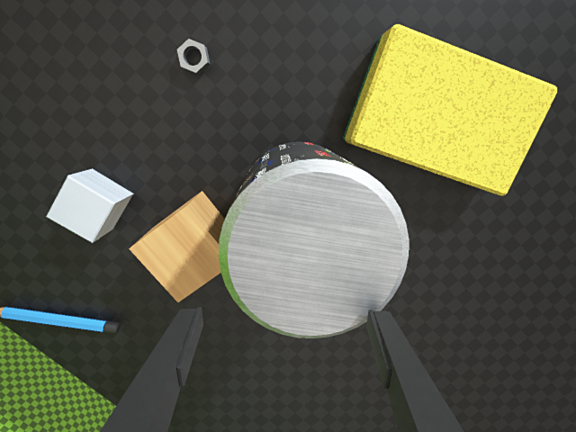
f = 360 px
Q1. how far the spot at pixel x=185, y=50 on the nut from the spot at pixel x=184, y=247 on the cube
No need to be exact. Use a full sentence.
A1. The spot at pixel x=185, y=50 on the nut and the spot at pixel x=184, y=247 on the cube are 12 cm apart.

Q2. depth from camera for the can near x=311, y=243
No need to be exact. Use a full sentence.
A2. Relative to the camera, the can near x=311, y=243 sits at a depth of 13 cm.

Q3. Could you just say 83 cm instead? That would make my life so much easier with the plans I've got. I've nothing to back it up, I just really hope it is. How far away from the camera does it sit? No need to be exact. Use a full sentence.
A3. The range from the camera to the can near x=311, y=243 is 13 cm.

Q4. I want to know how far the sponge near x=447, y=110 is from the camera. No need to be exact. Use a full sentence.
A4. The range from the camera to the sponge near x=447, y=110 is 20 cm.

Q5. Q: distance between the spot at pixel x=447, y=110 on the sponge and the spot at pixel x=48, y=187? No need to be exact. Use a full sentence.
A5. Between the spot at pixel x=447, y=110 on the sponge and the spot at pixel x=48, y=187, the distance is 25 cm.

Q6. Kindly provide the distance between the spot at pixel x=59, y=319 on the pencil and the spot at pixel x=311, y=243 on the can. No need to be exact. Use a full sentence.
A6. Going straight from the spot at pixel x=59, y=319 on the pencil to the spot at pixel x=311, y=243 on the can covers 22 cm.

